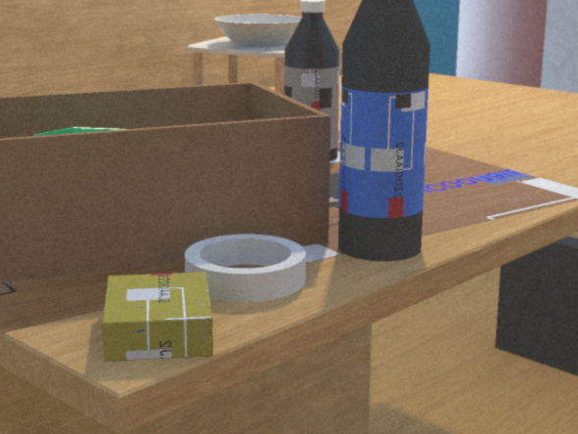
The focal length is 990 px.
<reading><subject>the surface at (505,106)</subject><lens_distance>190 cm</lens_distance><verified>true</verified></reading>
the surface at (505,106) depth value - 190 cm.
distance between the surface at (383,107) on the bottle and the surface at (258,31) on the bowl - 76 cm.
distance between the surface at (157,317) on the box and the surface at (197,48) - 102 cm.
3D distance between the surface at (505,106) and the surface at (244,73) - 55 cm.
